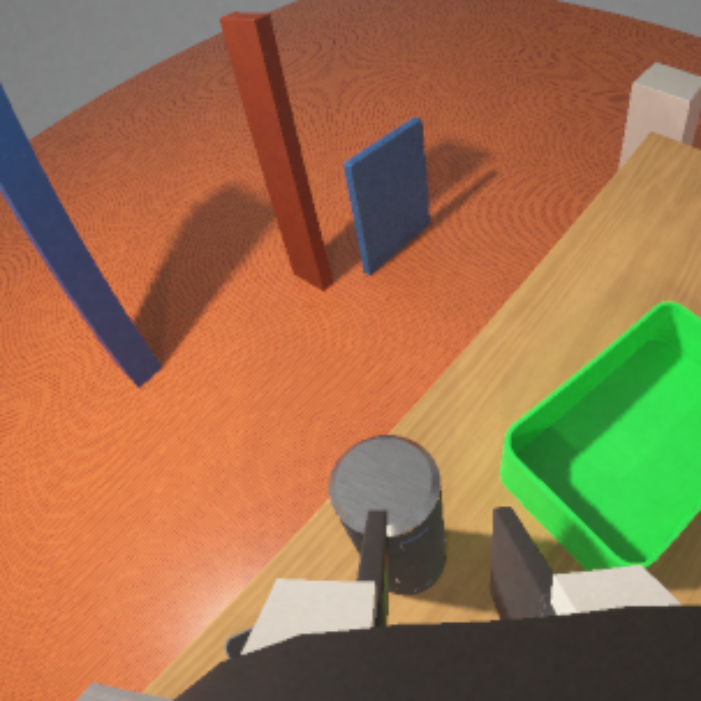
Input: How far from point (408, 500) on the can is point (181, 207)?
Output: Roughly 237.9 cm.
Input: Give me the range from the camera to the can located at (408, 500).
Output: Roughly 23.5 cm.
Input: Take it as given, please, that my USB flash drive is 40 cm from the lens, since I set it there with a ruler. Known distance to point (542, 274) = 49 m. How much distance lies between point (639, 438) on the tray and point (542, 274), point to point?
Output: Roughly 19.3 cm.
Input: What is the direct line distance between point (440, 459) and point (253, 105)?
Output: Roughly 127.1 cm.
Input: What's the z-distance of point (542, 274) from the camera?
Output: 49 m can't be right. It looks like about 48.9 cm.
